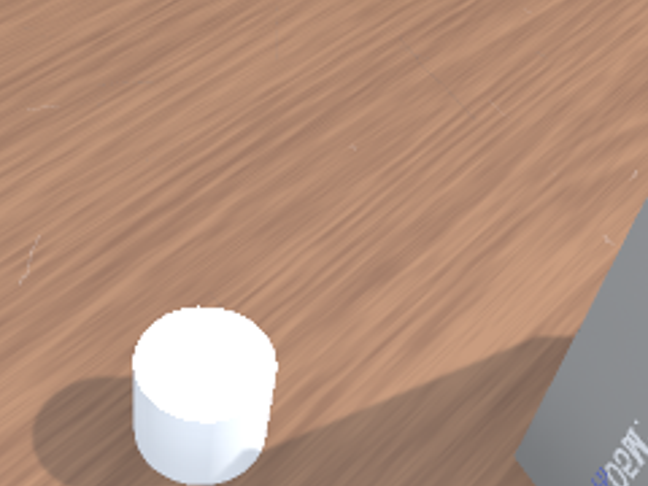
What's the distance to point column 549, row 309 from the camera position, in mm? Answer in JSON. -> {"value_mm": 294}
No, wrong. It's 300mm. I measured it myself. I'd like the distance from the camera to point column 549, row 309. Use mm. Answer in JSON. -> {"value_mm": 300}
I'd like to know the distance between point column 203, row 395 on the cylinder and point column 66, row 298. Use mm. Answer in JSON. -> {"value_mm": 66}
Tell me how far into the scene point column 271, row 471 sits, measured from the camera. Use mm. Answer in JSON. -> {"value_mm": 253}
